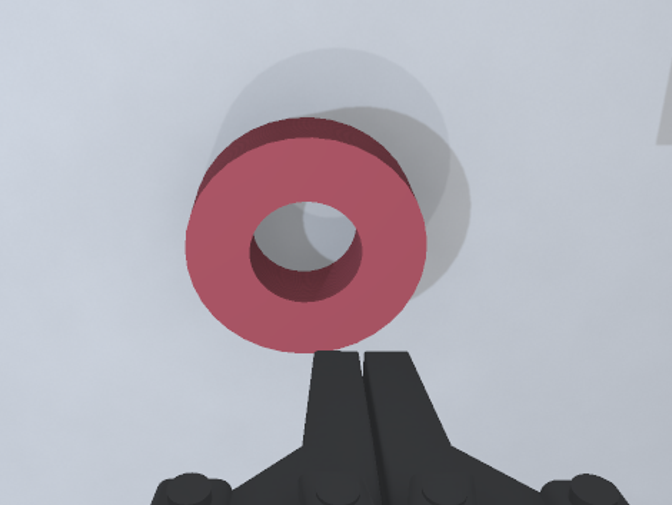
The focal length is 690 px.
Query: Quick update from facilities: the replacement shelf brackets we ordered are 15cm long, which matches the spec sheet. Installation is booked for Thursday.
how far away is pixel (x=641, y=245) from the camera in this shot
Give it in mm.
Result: It's about 224 millimeters away.
